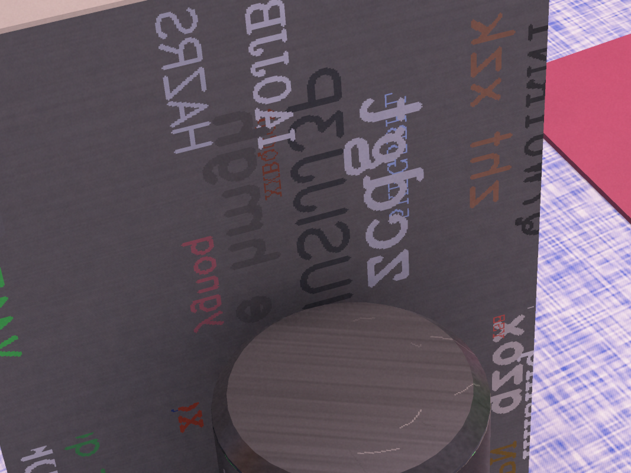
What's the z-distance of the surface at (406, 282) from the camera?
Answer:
Roughly 42.5 centimetres.
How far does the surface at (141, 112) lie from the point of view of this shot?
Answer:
It's roughly 36.4 centimetres from the lens.
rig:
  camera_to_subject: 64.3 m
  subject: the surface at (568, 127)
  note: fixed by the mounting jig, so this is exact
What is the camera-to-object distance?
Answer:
About 64.3 centimetres, going by the photo. Is 64.3 m a typo?
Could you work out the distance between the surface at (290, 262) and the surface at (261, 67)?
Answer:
~6 centimetres
